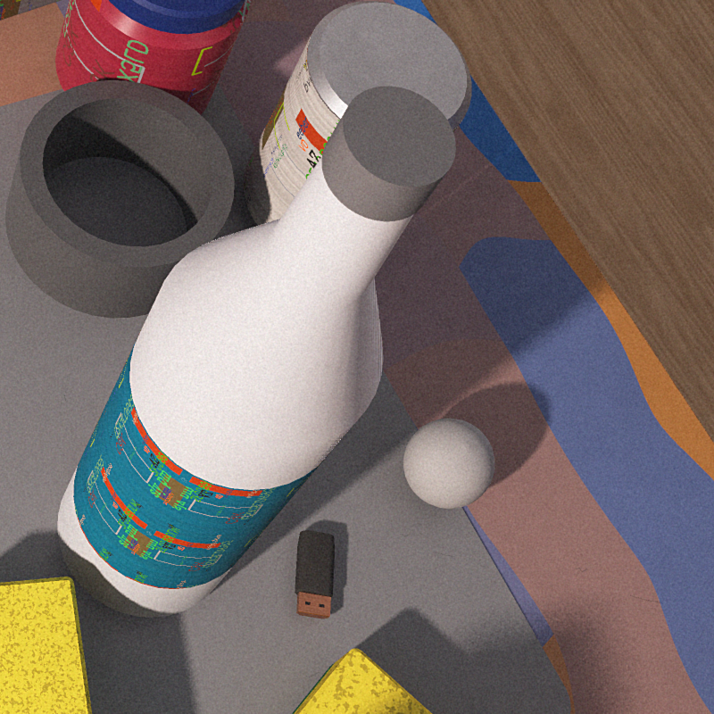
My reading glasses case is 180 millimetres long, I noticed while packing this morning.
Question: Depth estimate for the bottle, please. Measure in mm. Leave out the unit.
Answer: 446

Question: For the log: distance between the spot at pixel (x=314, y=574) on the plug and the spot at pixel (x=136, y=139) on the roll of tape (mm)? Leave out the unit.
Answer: 217

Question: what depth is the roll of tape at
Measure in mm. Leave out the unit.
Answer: 705

